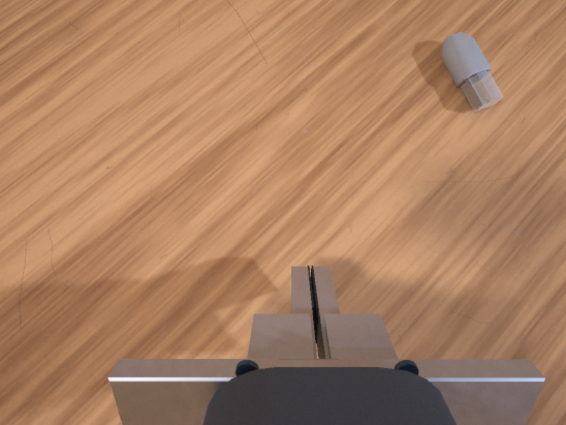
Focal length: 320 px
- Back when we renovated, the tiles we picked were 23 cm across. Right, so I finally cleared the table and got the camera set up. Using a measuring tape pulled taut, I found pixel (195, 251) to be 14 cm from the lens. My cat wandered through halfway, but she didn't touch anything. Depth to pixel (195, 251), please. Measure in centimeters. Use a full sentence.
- Measured from the camera, pixel (195, 251) is 14 cm away.
